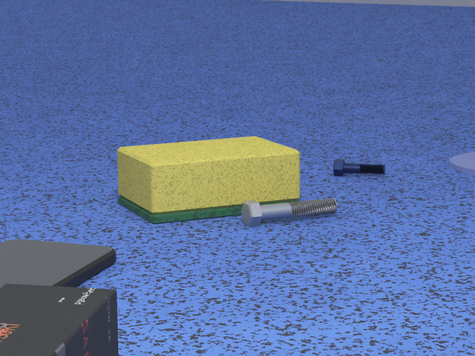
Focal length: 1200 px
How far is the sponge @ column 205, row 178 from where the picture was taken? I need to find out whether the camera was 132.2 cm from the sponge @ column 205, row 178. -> ~78.6 cm.
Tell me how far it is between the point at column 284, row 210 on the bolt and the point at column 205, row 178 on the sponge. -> ~5.6 cm.
